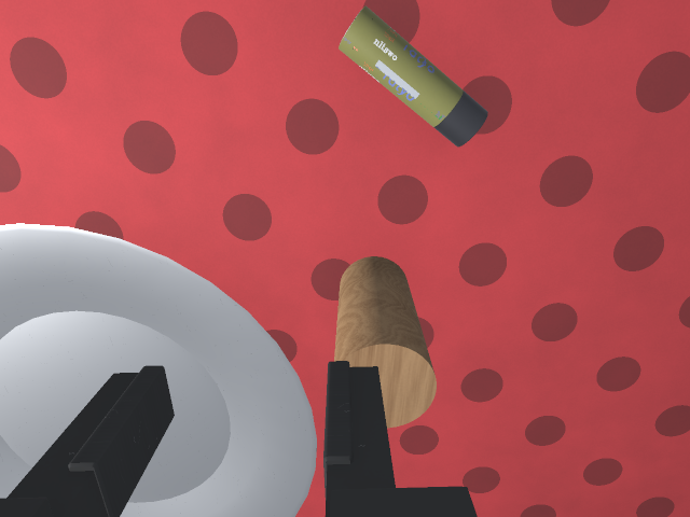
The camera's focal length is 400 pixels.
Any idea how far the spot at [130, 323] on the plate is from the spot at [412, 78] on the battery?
0.188 m
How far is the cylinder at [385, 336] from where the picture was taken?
0.136 m
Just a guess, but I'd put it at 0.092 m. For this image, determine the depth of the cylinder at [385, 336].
0.136 m
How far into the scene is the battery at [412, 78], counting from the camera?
0.157 m
